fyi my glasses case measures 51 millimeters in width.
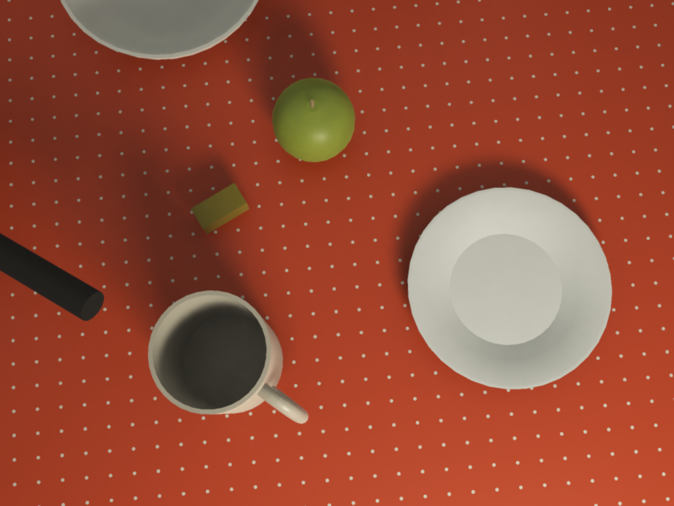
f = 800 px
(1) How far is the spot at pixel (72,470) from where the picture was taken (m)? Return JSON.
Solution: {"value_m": 0.622}
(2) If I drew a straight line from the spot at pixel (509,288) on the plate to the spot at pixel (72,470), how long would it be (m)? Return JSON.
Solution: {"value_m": 0.374}
